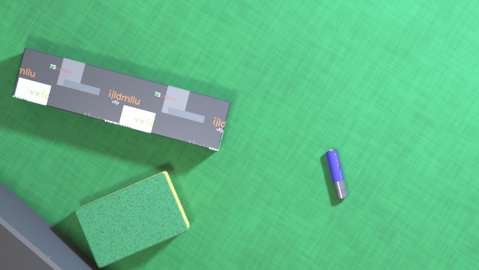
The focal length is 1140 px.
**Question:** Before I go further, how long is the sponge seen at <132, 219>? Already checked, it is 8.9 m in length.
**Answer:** Roughly 8.9 cm. The 8.9 m figure must have the wrong number or unit.

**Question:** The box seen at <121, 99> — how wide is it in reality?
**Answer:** approximately 4.5 cm

